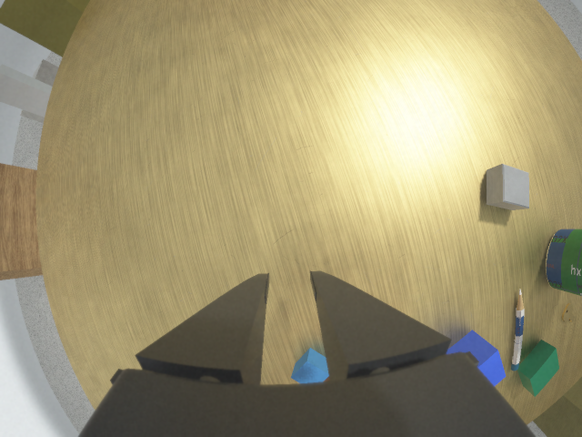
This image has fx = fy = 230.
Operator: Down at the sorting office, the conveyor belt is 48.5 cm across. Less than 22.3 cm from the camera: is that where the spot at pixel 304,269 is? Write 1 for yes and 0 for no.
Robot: 1
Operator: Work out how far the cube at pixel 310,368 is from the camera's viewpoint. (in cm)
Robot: 15.6
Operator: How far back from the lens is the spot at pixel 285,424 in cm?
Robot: 2.4
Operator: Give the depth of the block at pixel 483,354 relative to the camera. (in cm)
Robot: 11.6
